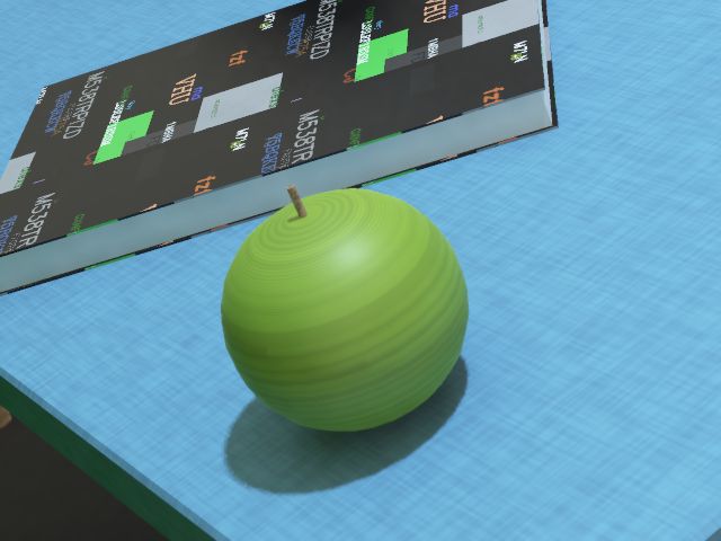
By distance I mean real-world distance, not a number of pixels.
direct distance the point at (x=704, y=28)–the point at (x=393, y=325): 24.3 cm
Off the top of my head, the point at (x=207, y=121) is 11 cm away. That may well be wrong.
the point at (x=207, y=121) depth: 72.4 cm
